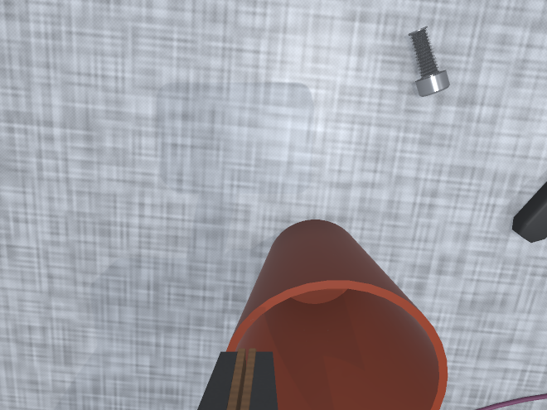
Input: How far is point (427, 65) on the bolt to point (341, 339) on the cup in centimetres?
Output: 14.8 centimeters.
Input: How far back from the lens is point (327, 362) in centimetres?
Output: 20.3 centimeters.
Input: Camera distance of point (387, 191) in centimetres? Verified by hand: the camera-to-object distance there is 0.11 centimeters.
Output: That 0.11 centimeters doesn't fit this picture. I'd estimate 23.4 centimeters.
